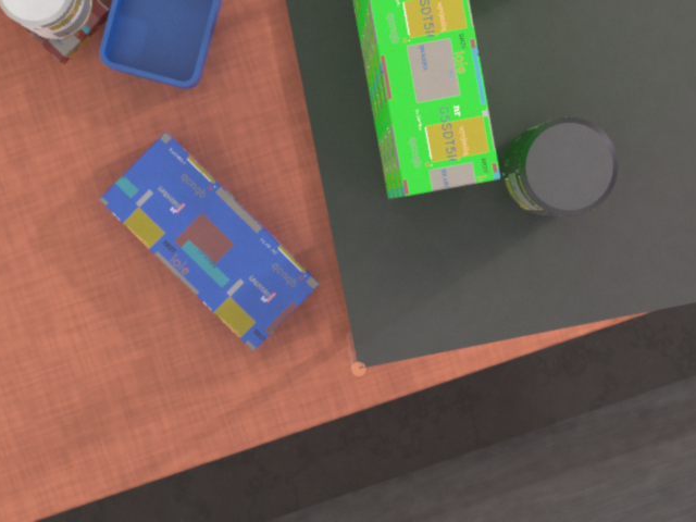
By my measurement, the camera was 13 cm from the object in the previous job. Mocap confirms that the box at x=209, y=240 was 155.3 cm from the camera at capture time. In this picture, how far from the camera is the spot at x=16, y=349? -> The depth is 158.9 cm.
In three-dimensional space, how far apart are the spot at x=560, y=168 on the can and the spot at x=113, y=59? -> Straight line: 57.9 cm.
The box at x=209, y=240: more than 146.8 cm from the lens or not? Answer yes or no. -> yes
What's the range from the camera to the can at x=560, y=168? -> 113.9 cm.
